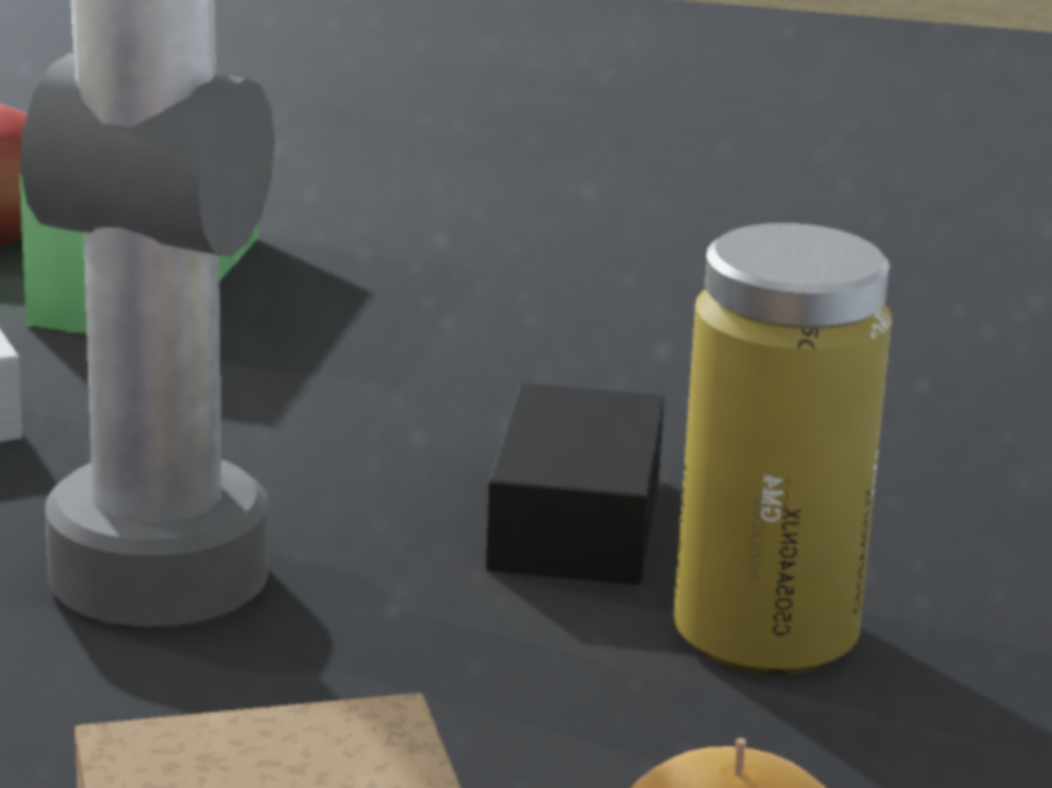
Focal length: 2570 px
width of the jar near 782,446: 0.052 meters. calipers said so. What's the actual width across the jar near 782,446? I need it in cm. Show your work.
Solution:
Real size = 5.2 cm, as given
Answer: 5.2 cm
